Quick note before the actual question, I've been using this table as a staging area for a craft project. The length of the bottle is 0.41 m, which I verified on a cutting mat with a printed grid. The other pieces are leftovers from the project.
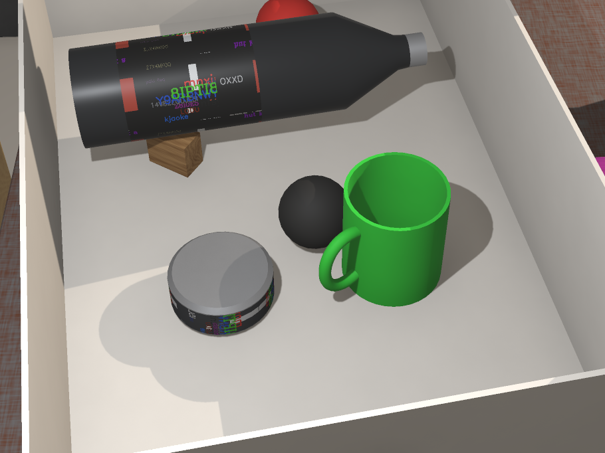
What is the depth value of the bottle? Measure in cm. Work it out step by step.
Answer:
Actual span: about 41.0 cm (given)
Endpoints: (73, 99), (426, 48)
Span in the image = sqrt((426 - 73)^2 + (99 - 48)^2) = 357 px
Focal length: about 1070 px
Distance = focal length * actual span / span in the image = 1070 * 41.0 / 357 = 122.9 cm
